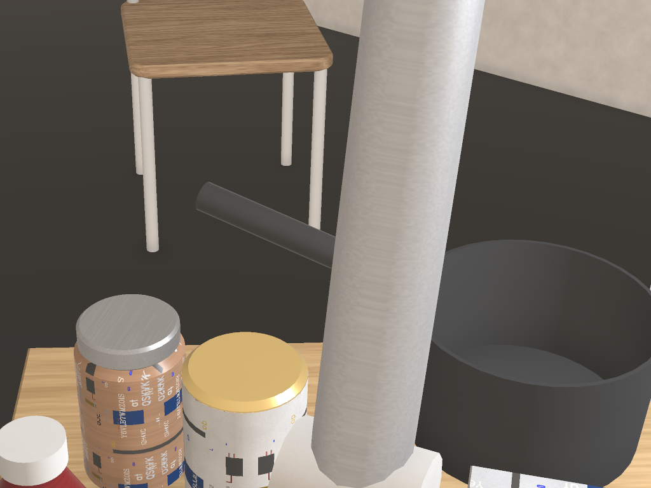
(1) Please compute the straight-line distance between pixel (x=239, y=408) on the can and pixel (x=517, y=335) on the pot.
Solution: 30.1 centimetres
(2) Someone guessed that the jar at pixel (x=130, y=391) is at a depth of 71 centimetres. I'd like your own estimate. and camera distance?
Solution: 66.8 centimetres
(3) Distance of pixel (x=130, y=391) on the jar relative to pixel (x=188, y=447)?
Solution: 4.7 centimetres
